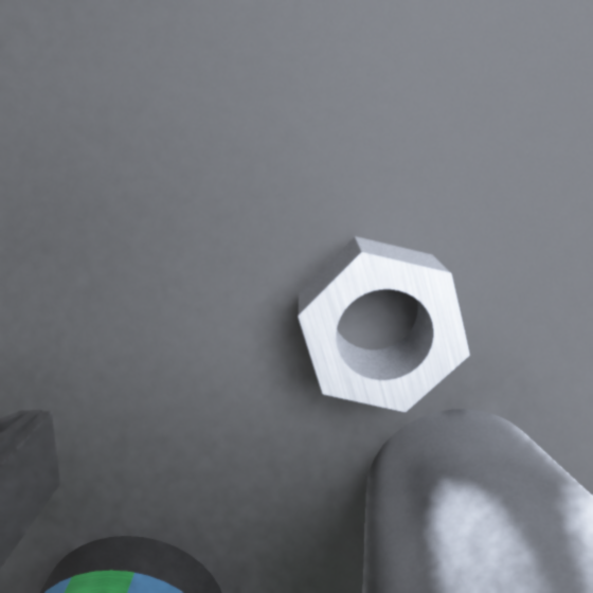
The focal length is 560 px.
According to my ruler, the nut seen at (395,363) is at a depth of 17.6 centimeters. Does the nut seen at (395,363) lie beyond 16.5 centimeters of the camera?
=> Yes
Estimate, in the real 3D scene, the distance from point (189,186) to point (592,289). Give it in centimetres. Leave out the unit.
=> 13.4
